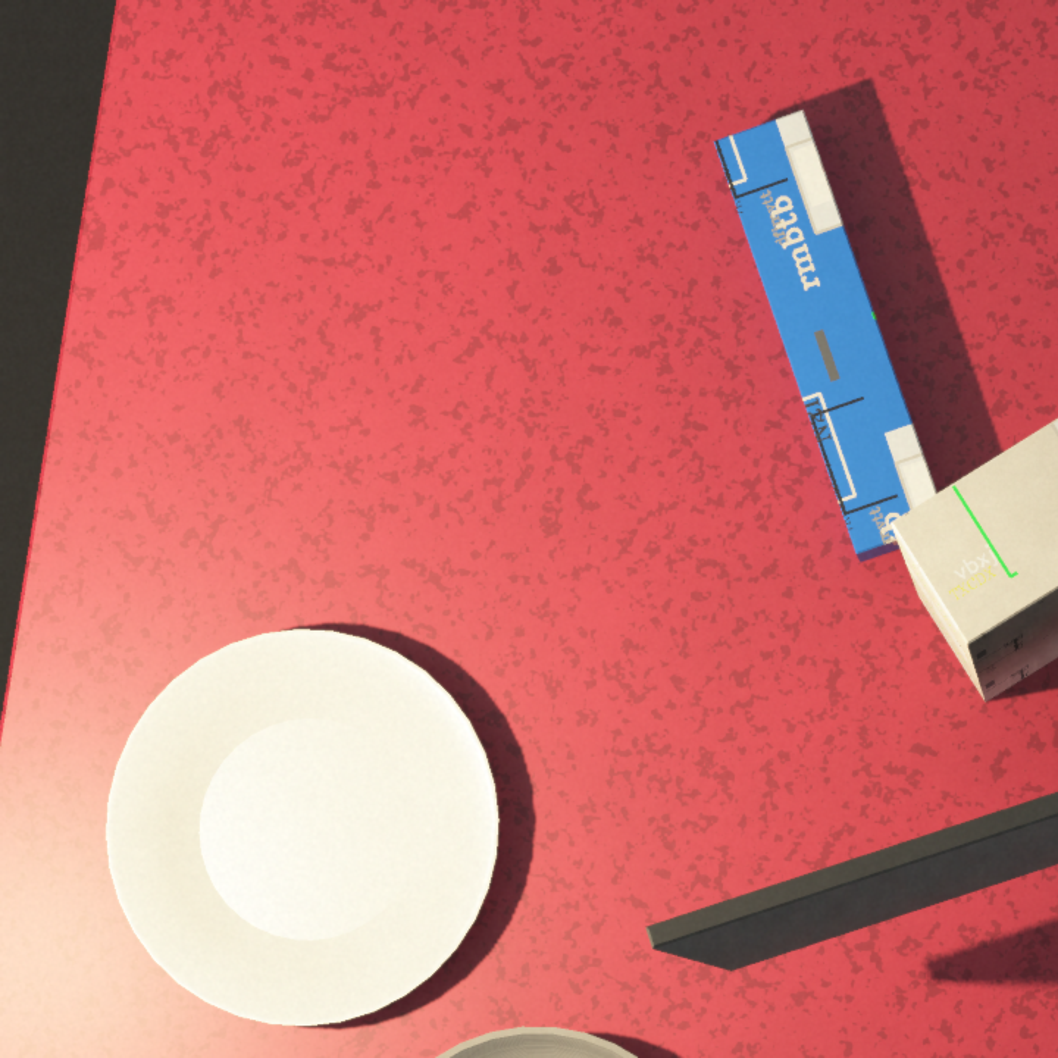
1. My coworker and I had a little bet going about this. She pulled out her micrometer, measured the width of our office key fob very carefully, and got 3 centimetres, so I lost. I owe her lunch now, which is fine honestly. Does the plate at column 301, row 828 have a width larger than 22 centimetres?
no
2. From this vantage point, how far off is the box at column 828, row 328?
It's 209 centimetres away.
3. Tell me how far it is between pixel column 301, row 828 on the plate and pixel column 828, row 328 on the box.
It comes to 32 centimetres.
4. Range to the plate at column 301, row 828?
The depth is 212 centimetres.
